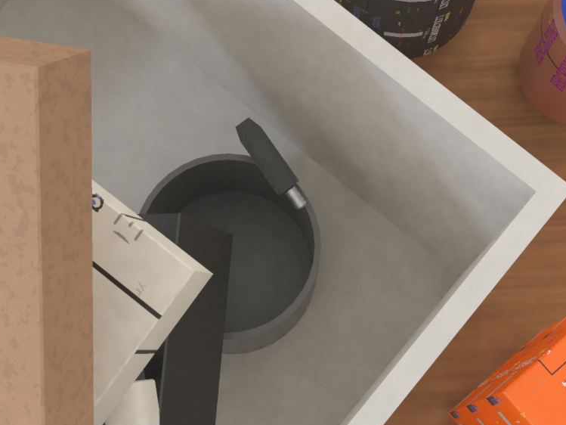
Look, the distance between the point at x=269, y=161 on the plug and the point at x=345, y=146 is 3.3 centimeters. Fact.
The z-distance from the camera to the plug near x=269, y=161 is 51.9 centimeters.
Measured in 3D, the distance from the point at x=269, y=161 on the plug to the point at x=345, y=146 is 3.3 centimeters.
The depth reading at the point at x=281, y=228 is 58.6 centimeters.
